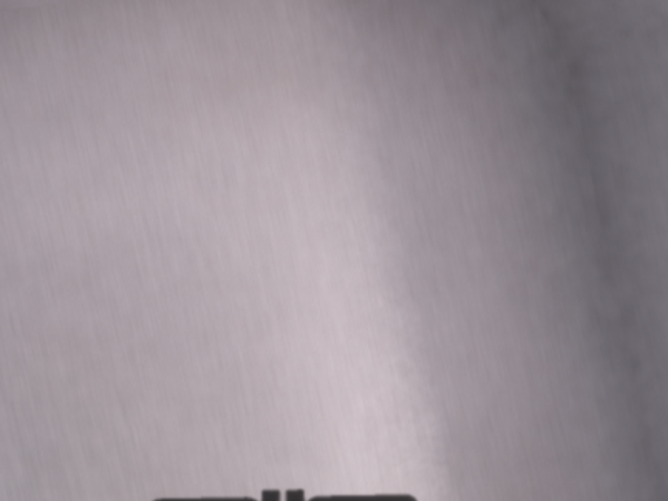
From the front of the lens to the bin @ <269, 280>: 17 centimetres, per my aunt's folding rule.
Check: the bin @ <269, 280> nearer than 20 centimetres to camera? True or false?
true
